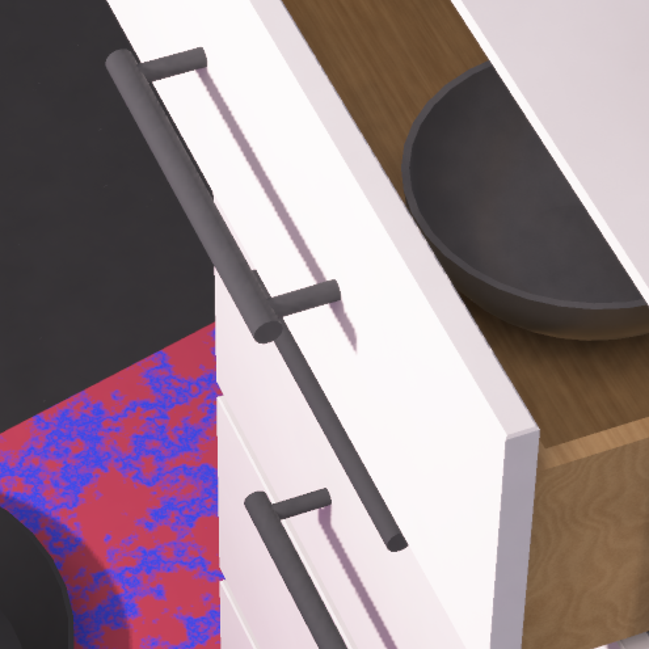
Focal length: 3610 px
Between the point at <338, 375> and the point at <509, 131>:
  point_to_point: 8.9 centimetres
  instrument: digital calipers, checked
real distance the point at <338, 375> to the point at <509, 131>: 8.9 centimetres
